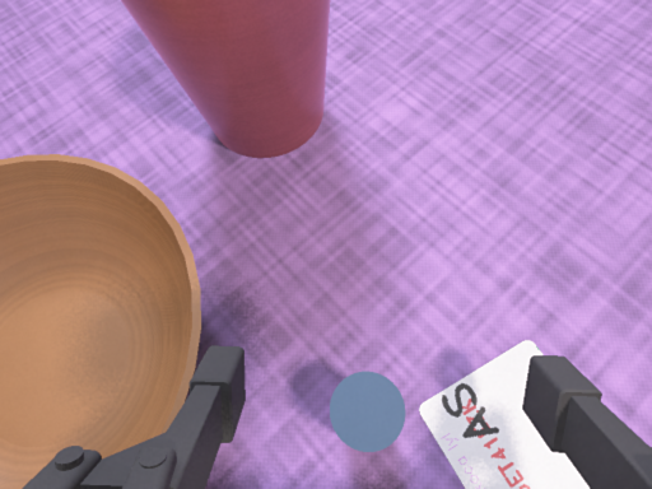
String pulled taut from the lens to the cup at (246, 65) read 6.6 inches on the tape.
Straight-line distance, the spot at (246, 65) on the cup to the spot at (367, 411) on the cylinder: 5.2 inches.
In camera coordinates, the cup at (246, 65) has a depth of 6.6 inches.
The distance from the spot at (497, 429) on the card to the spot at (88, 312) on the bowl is 7.3 inches.
